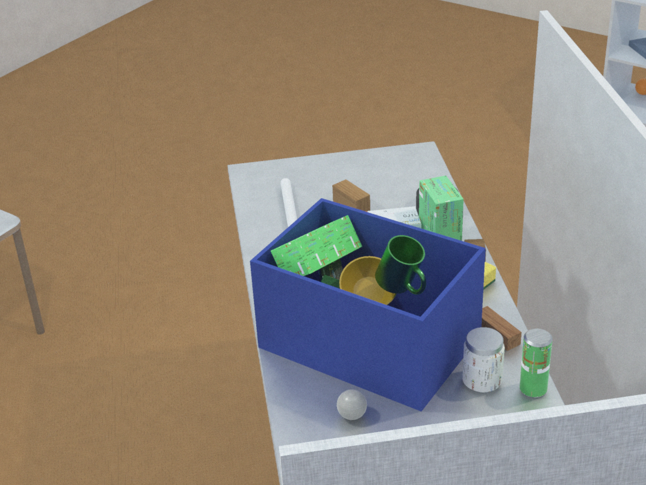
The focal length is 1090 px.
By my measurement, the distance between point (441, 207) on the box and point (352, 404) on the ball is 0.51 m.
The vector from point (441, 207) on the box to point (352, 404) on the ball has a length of 0.51 m.
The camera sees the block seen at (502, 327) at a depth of 2.05 m.
